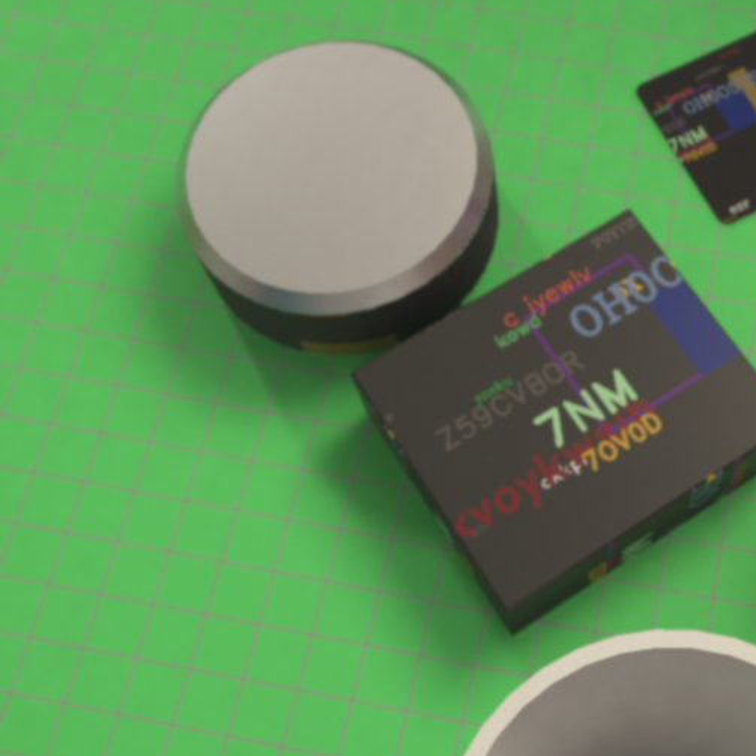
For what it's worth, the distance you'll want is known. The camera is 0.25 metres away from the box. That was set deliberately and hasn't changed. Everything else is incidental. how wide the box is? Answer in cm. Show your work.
Distance from the camera ≈ 25.0 cm (from the question)
Opposite edges: (429, 506), (716, 319)
Apparent size = √((716 - 429)² + (506 - 319)²) = 343 px
Focal length ≈ 1370 px
Actual size = distance from the camera · apparent size / focal length = 25.0 · 343 / 1370 = 6.3 cm
